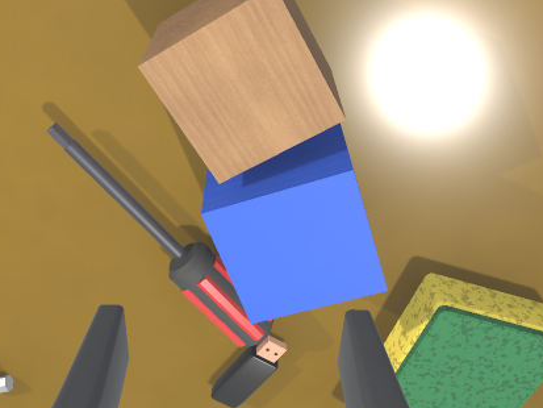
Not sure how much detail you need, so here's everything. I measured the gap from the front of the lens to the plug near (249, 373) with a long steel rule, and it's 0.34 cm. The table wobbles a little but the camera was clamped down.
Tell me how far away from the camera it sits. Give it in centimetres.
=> That 0.34 cm doesn't fit this picture. I'd estimate 32.6 cm.
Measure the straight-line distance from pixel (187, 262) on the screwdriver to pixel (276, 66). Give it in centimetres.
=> 11.3 cm
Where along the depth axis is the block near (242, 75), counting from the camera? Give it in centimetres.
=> 19.6 cm
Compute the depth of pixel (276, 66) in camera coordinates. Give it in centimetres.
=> 19.5 cm
